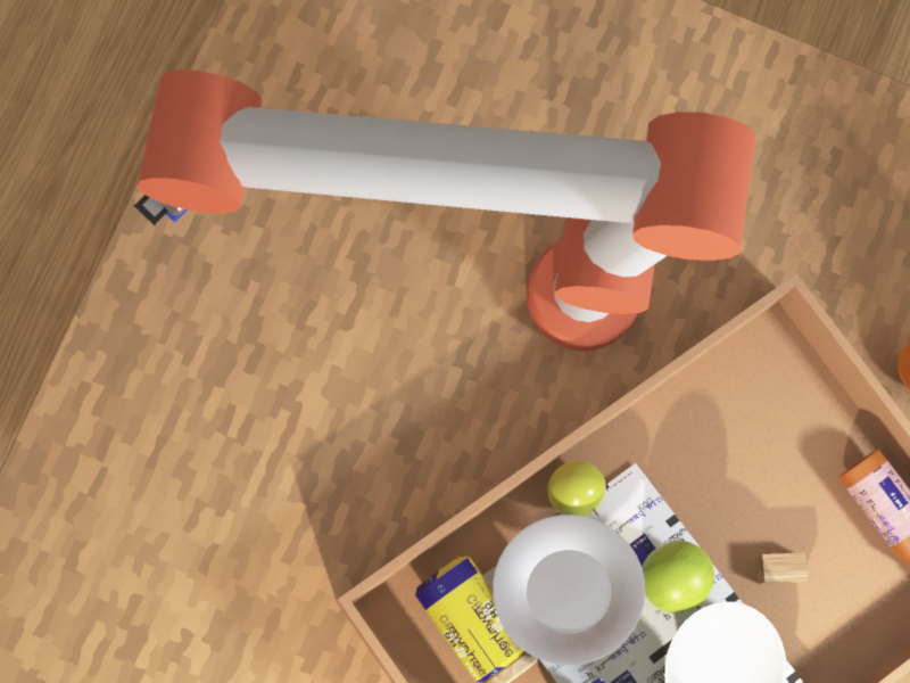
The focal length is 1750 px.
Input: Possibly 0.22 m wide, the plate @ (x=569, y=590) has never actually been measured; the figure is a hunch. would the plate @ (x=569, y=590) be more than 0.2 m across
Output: No.
